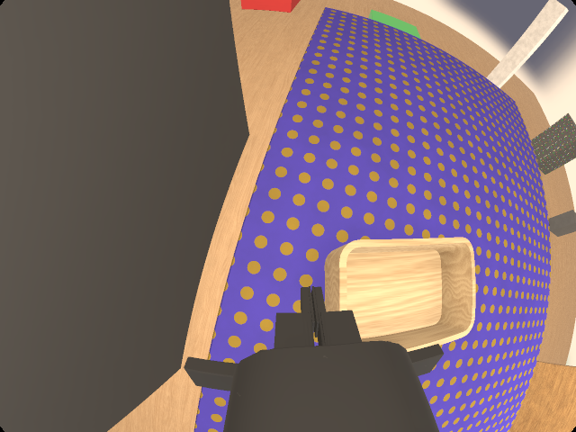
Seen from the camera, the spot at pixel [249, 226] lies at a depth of 26.1 centimetres.
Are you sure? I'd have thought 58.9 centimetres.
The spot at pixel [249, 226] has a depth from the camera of 26.1 centimetres.
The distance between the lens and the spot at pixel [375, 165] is 29.2 centimetres.
